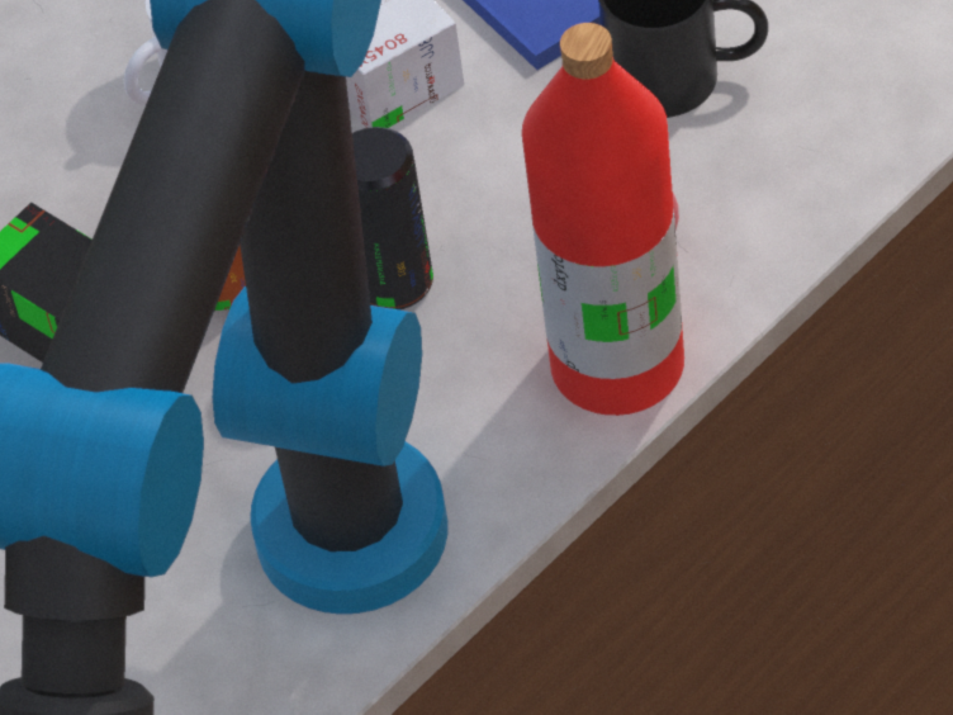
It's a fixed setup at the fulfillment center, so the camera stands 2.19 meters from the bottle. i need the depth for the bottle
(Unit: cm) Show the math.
Depth ≈ 219.0 cm, as given
So the depth is 219.0 cm.
